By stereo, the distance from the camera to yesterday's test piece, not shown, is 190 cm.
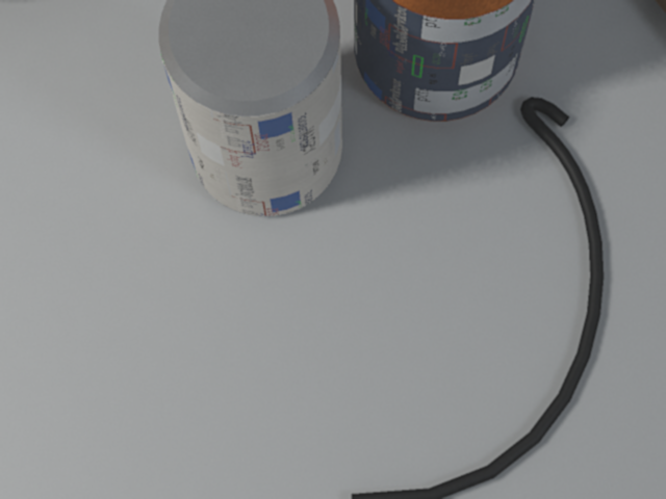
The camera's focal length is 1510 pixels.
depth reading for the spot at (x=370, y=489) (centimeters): 61.6
